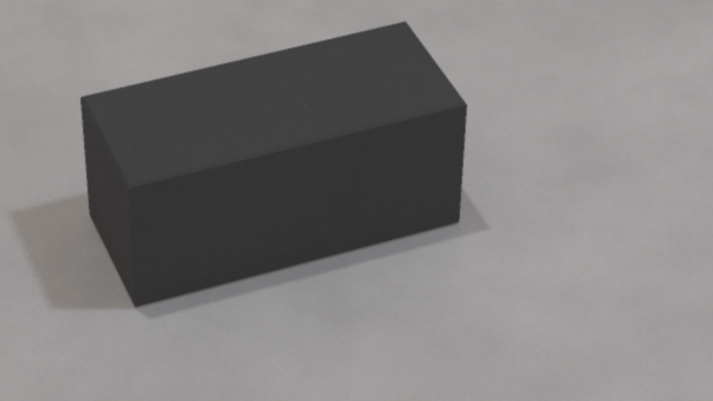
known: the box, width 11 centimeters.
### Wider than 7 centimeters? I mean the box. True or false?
True.

